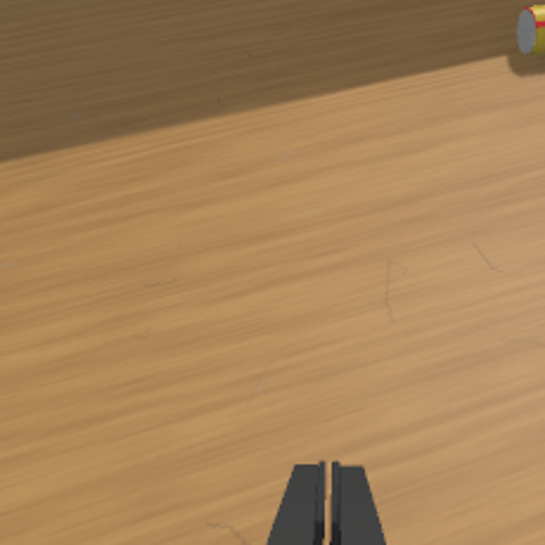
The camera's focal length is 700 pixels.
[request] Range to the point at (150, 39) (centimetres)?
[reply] ~24 centimetres
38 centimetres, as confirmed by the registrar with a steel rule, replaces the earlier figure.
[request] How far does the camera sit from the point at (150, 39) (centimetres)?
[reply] 38 centimetres
